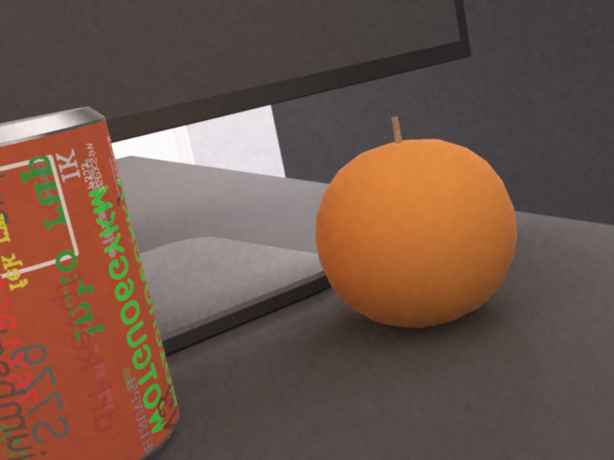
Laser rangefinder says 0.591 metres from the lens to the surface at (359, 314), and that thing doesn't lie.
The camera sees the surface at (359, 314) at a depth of 0.591 metres.
